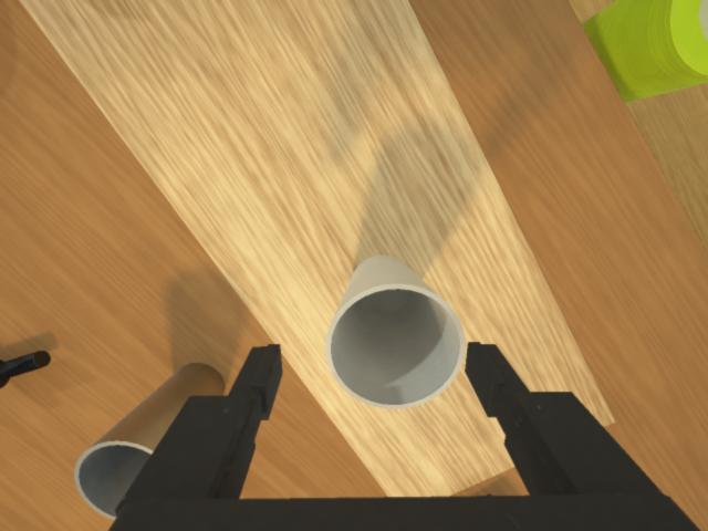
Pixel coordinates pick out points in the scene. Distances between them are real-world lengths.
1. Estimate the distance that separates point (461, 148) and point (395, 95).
6.6 cm.
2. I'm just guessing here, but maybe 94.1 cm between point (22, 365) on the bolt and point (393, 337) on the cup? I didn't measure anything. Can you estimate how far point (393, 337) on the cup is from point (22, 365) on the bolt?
32.9 cm.
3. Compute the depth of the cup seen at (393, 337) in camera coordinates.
27.2 cm.
